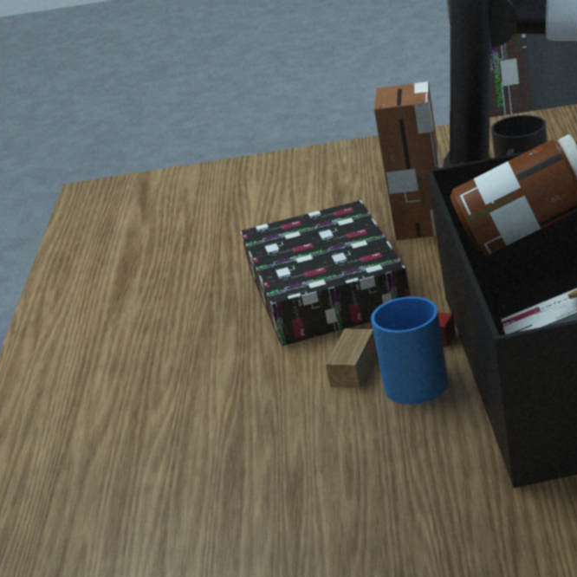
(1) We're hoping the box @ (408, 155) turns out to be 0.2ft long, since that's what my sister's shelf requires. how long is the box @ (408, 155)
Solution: 0.7ft
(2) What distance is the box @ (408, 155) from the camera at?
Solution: 5.3ft
